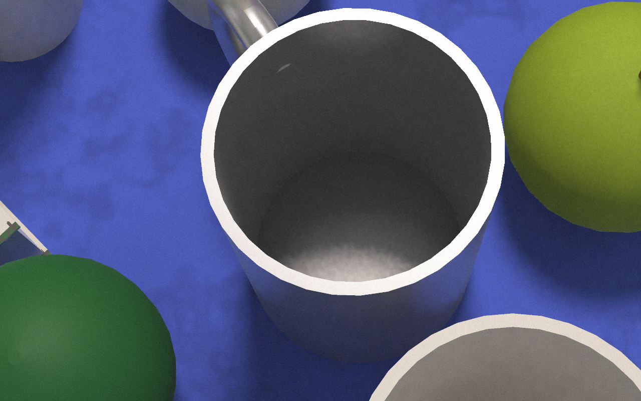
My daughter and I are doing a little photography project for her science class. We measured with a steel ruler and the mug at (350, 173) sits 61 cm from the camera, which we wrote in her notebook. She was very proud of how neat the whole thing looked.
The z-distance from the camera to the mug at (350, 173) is 61 cm.
